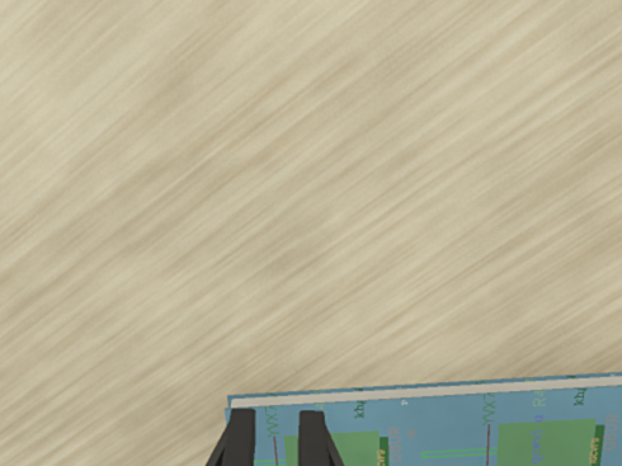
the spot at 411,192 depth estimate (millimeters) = 202
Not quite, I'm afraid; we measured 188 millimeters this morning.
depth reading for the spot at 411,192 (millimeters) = 188
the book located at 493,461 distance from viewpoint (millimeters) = 209
